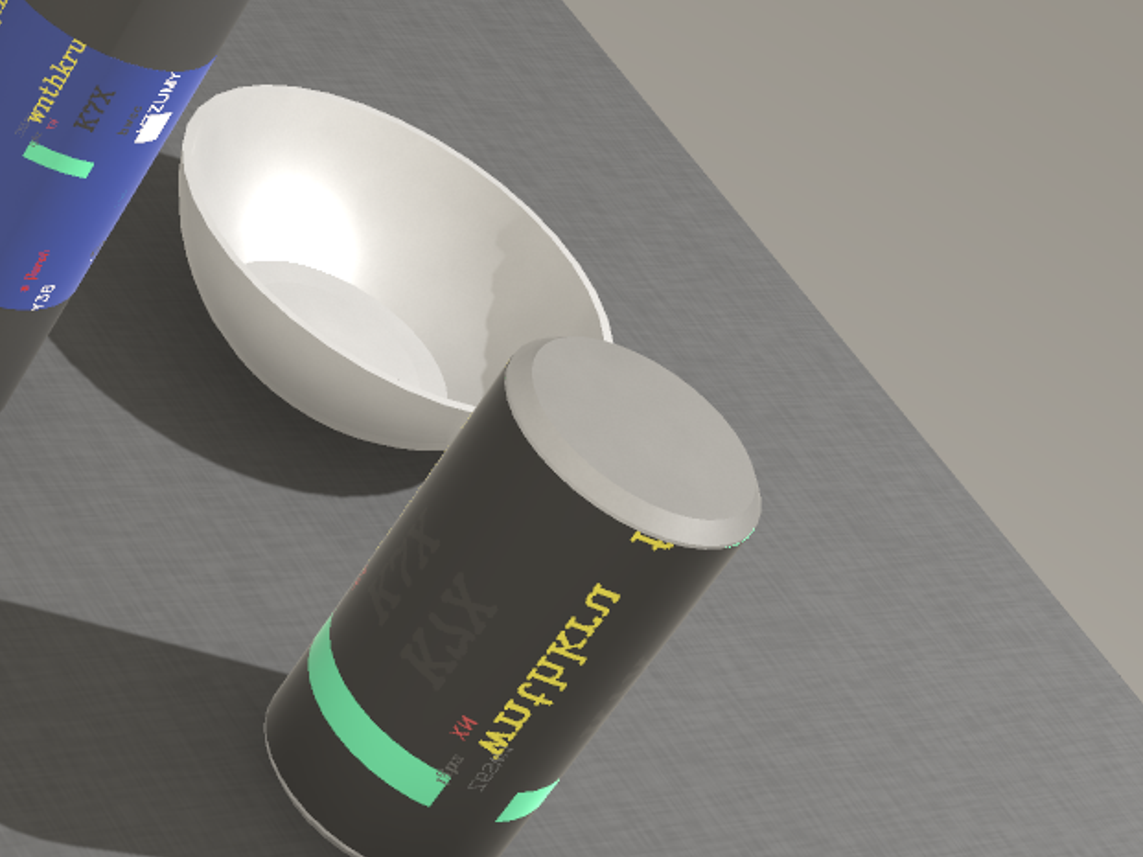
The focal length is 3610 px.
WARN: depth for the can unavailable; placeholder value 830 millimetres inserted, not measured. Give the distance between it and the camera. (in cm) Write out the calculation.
True span: about 13.3 cm
Edges: (332, 843), (680, 379)
Span in pixels = sqrt((680 - 332)^2 + (843 - 379)^2) = 580 px
Distance = focal length * true span / span in pixels = 3610 * 13.3 / 580 = 82.8 cm
